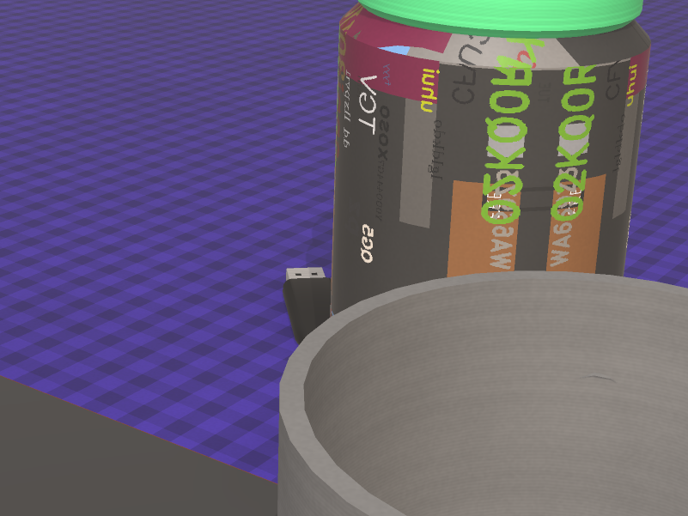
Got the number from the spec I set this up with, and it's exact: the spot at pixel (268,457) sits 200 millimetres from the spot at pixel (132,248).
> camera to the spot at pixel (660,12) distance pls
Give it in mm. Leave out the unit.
1188
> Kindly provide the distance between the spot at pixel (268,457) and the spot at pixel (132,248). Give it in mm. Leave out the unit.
200
